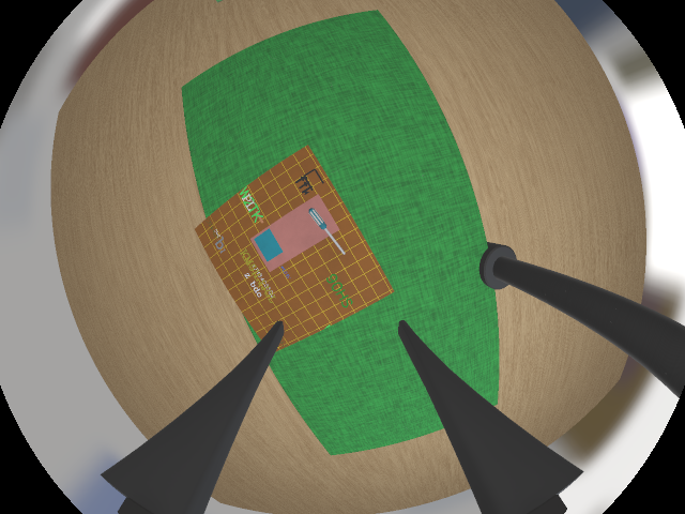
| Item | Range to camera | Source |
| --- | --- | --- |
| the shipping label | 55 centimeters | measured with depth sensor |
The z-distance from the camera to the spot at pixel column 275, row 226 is 39.4 centimeters.
